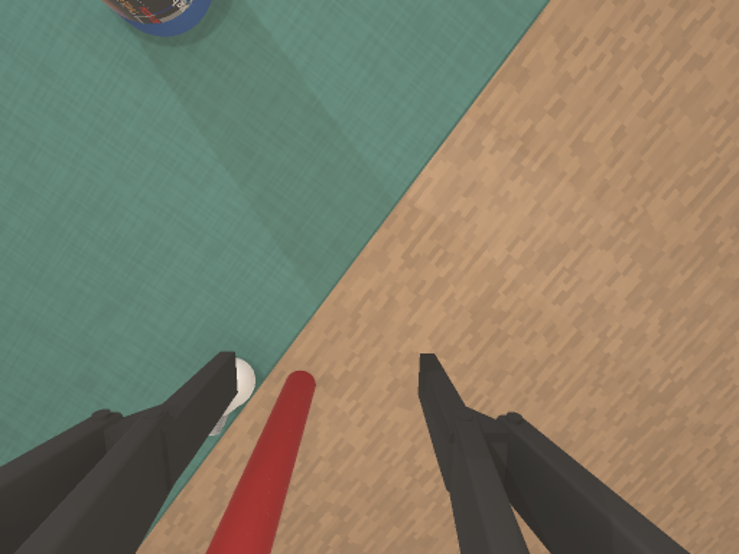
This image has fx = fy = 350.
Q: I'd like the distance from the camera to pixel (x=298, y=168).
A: 23.5 cm.
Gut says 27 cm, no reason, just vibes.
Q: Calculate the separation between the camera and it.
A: 23.5 cm.
